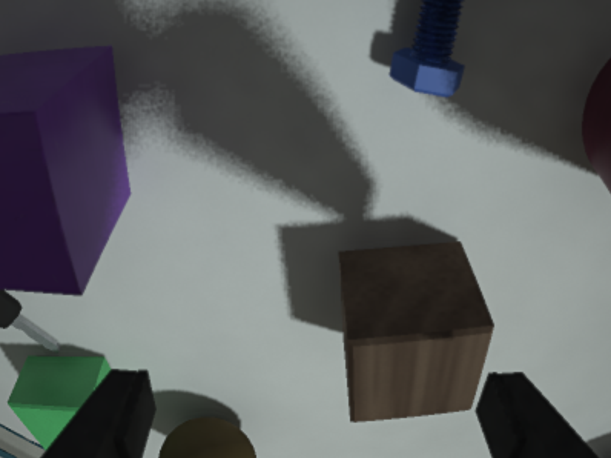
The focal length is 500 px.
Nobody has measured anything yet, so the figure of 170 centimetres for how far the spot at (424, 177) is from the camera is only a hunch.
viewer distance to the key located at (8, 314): 16.4 centimetres.
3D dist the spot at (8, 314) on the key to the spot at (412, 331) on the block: 14.7 centimetres.
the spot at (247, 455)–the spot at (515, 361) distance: 11.6 centimetres.
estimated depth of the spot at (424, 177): 13.8 centimetres.
